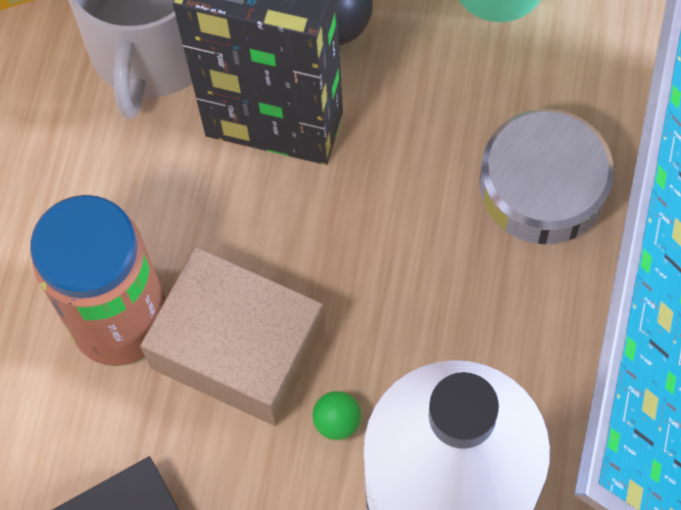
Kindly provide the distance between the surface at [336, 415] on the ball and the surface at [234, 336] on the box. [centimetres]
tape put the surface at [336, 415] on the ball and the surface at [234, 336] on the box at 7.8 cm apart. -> 7.8 cm
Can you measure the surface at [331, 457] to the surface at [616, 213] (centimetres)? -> 24.6 cm
